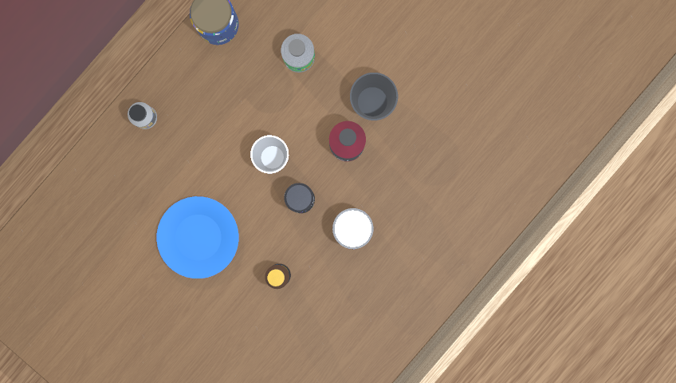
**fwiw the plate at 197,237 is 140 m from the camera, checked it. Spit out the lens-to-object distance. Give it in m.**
About 2.41 m, going by the photo. Is 140 m a typo?

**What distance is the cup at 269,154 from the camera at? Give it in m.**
2.41 m.

